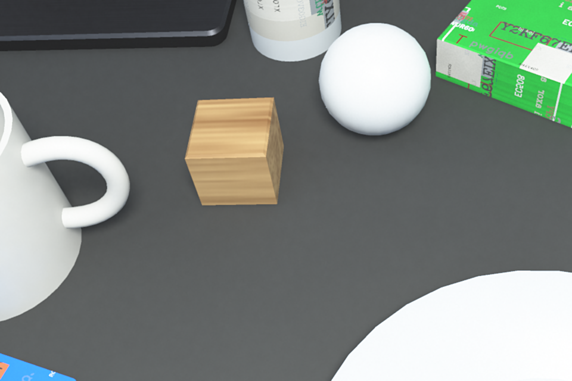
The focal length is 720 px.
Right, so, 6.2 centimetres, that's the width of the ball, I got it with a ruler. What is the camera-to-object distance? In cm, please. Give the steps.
Physical size = 6.2 cm (as stated)
Opposite edges: (319, 79), (430, 79)
Apparent size = 430 - 319 = 111 px
Distance from the camera = focal length × physical size / apparent size = 720 × 6.2 / 111 = 40.2 cm
